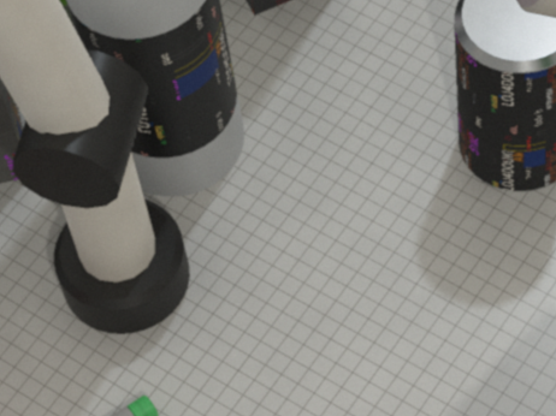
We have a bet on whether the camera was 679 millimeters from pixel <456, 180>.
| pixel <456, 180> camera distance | 1190 millimeters |
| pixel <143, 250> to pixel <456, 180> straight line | 182 millimeters |
